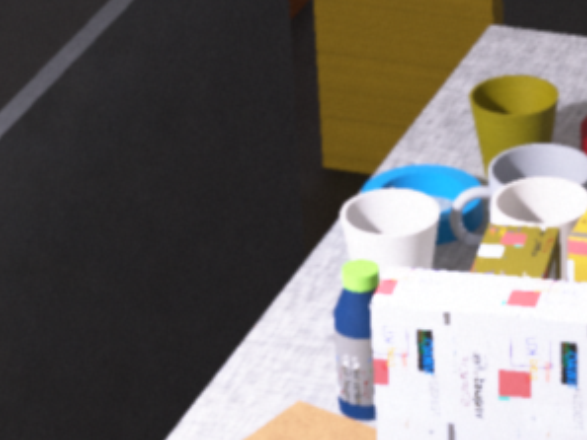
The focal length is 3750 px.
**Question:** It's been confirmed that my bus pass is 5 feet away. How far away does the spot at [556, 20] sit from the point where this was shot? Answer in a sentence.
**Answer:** The scene depth at the spot at [556, 20] is 16.7 feet.

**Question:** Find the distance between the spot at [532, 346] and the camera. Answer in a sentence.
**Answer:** Along the camera's viewing axis, the spot at [532, 346] is 8.7 feet out.

